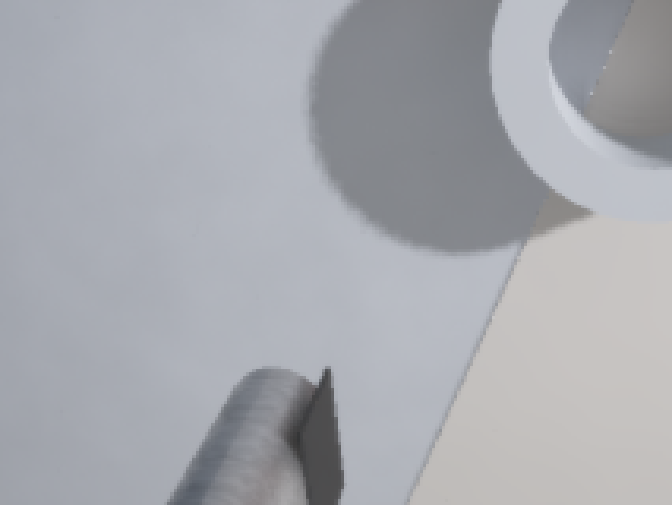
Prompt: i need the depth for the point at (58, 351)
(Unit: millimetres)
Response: 477 mm

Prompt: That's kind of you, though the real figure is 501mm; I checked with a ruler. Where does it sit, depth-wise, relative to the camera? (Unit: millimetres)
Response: 501 mm

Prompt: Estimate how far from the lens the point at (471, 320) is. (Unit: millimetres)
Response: 451 mm

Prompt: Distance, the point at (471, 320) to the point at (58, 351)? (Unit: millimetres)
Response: 207 mm

